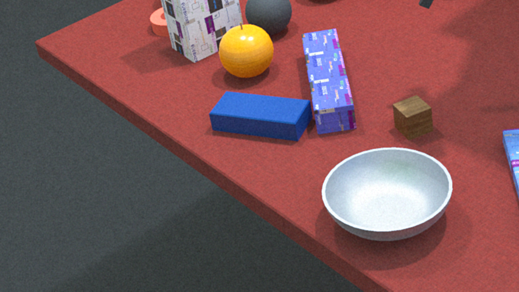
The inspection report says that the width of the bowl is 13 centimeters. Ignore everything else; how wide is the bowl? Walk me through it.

Real span ≈ 13.0 cm (your figure)
Answer: 13.0 cm
